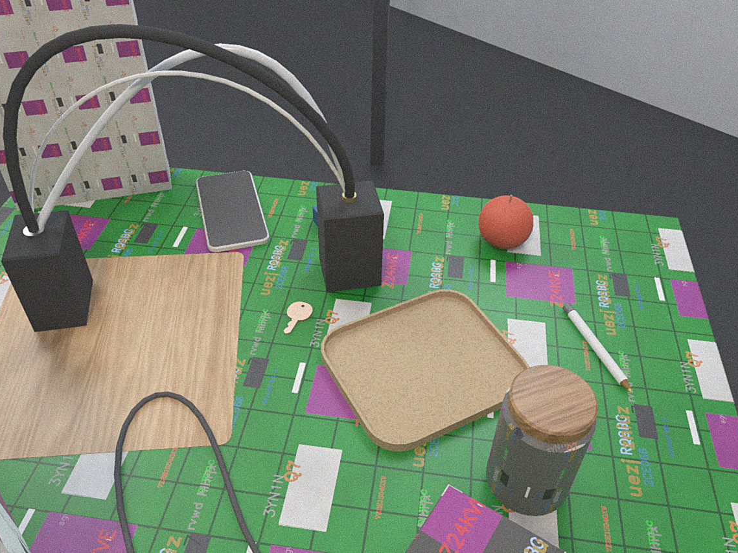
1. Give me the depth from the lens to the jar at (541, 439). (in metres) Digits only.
0.518
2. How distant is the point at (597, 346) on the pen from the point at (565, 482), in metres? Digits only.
0.209
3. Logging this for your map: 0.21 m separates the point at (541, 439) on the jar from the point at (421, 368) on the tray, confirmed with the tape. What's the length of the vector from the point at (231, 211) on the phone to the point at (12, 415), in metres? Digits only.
0.361
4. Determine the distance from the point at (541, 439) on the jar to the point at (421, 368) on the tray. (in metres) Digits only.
0.21
